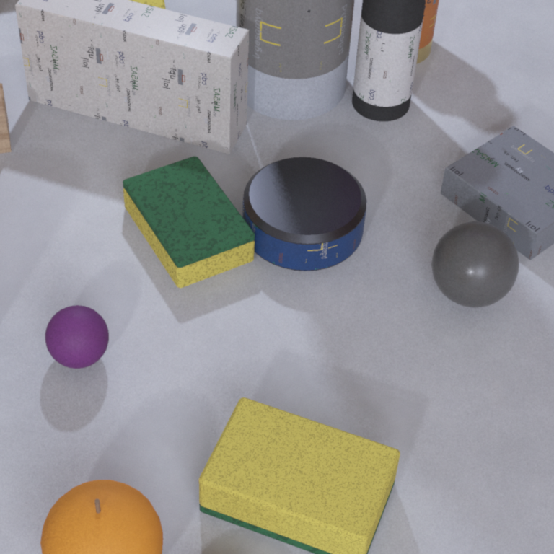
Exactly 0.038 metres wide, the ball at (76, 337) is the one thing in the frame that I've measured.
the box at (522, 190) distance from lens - 0.848 metres
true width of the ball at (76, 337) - 0.038 metres
